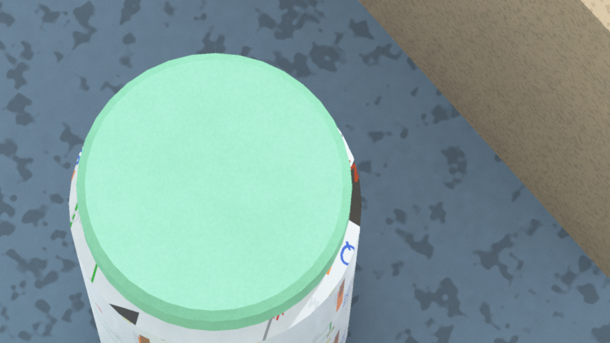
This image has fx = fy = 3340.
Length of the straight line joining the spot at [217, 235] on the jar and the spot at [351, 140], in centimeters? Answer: Roughly 16.4 cm.
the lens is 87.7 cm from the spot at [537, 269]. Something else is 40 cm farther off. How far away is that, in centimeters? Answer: 127.7 cm.
